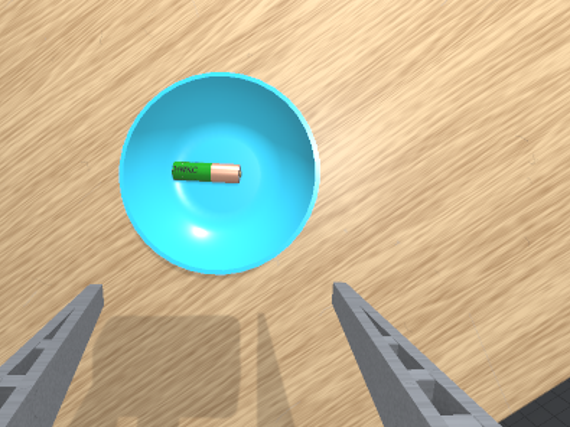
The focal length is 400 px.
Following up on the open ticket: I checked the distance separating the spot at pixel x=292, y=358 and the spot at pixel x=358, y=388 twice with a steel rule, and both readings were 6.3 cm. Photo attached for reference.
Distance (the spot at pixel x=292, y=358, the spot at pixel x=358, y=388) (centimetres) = 6.3
